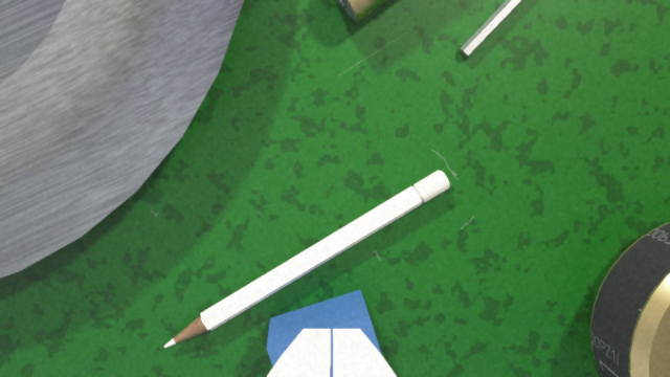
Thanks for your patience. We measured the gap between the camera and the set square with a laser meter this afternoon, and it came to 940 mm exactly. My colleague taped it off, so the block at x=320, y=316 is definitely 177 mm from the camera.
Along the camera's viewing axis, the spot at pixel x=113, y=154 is 162 mm out.
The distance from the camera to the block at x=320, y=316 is 177 mm.
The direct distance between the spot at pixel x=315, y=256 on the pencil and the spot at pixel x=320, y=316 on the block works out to 19 mm.
